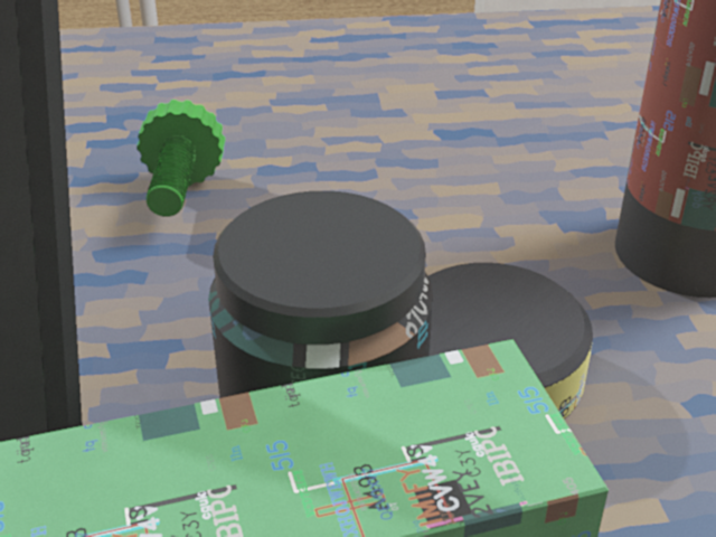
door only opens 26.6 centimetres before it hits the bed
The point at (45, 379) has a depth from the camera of 34.9 centimetres.
